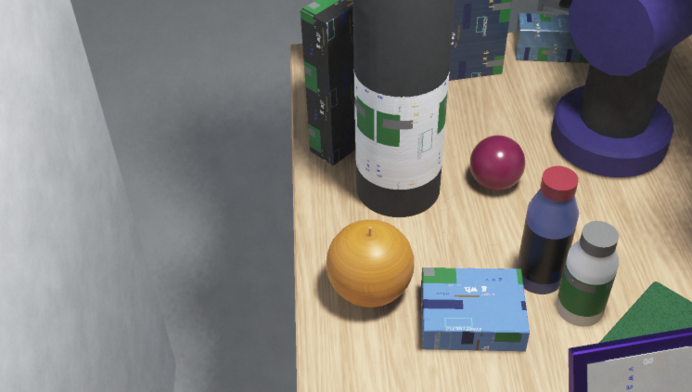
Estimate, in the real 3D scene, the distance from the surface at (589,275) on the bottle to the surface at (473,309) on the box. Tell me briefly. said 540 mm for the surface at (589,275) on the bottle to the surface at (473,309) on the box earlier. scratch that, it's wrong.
103 mm or so.
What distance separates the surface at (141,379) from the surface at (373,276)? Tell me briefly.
About 683 mm, straight-line.
